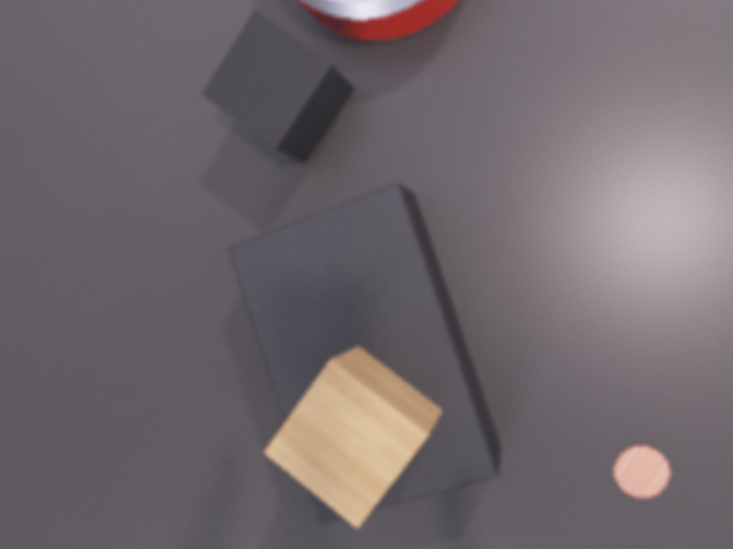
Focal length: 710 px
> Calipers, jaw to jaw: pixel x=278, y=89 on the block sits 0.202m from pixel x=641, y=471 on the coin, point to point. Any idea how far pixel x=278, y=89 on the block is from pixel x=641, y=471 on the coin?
0.202m
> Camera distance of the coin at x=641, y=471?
0.274m
